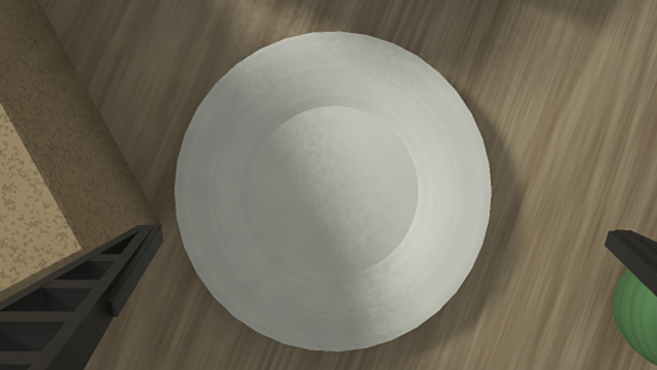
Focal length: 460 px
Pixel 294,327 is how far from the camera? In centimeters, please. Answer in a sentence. The distance between the lens and pixel 294,327 is 21.1 cm.
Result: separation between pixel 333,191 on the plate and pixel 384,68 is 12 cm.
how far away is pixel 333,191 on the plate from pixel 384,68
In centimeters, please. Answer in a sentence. The vector from pixel 333,191 on the plate to pixel 384,68 has a length of 12 cm.
